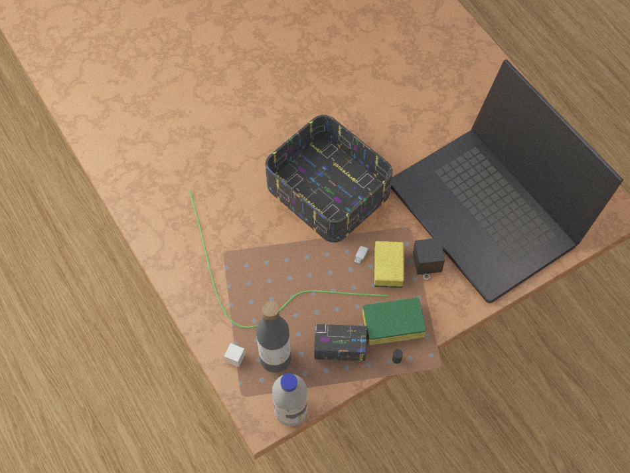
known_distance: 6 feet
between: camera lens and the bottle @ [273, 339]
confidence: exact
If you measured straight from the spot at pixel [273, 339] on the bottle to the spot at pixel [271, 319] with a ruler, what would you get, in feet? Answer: 0.2 feet
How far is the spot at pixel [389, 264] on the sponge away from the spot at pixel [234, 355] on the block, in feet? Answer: 1.2 feet
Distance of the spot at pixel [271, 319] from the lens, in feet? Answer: 5.8 feet
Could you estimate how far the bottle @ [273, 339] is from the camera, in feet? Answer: 6 feet
